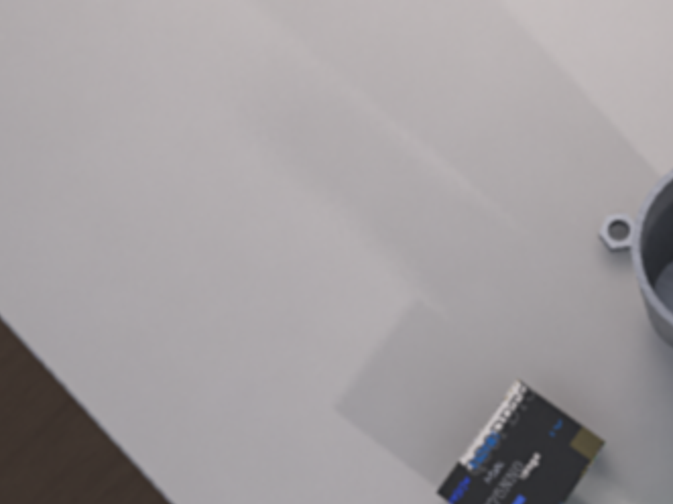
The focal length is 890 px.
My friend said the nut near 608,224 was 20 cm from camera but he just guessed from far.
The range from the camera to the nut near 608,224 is 40 cm.
